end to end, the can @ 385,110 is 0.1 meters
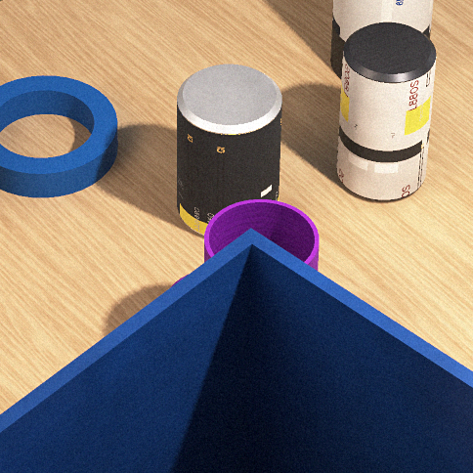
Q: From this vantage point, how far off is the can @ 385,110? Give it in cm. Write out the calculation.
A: True size ≈ 10.0 cm (given)
Edge pixels: (381, 200), (391, 23)
Size in the image = sqrt((391 - 381)^2 + (200 - 23)^2) = 177 px
Focal length ≈ 2550 px
Depth = focal length * true size / size in the image = 2550 * 10.0 / 177 = 144.1 cm
